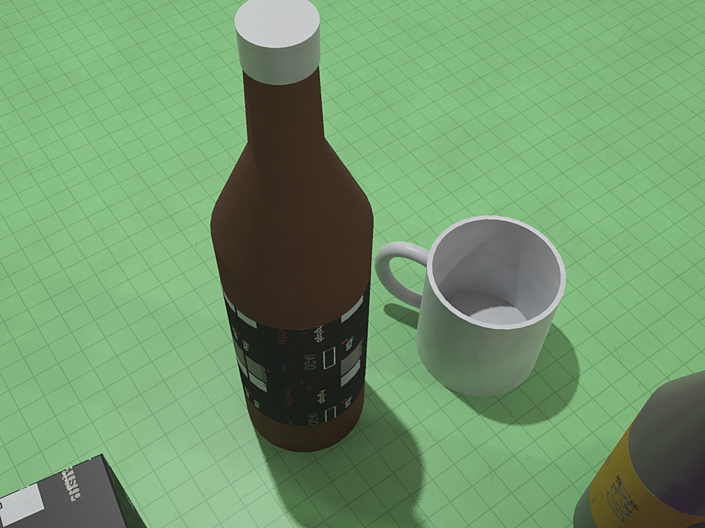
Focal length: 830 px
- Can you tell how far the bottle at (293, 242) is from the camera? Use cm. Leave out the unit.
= 35.3
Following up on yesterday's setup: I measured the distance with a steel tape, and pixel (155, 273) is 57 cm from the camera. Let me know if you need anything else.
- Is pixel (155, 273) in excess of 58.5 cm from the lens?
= Nope
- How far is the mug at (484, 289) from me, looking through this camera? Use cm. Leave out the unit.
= 55.7
